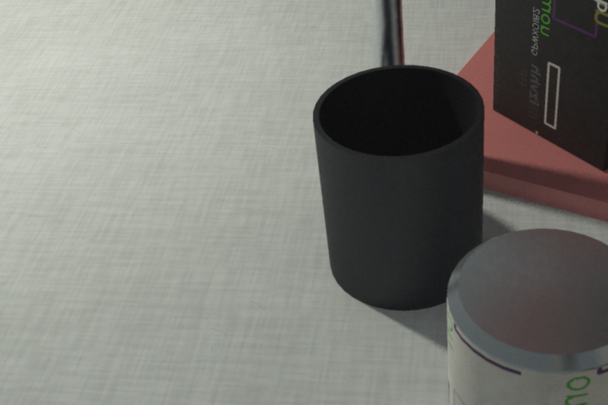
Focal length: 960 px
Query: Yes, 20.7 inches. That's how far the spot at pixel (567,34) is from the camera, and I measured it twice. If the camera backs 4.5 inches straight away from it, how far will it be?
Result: Going by the figure you gave, it's 25.2 inches.
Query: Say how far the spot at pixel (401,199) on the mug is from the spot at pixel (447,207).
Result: It comes to 1 inch.
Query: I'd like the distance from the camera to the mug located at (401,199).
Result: It's 17.9 inches away.
